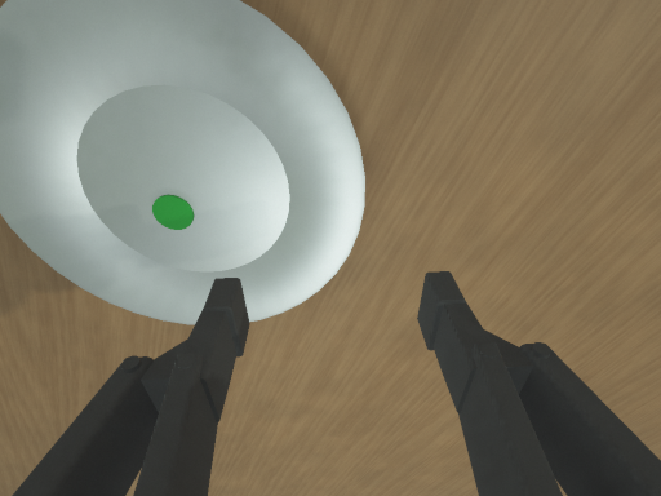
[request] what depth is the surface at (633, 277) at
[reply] Approx. 28 centimeters
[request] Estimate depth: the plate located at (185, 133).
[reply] Approx. 19.2 centimeters
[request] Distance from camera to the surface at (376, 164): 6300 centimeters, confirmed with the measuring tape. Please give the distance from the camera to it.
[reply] About 21.2 centimeters, going by the photo. Is 6300 centimeters a typo?
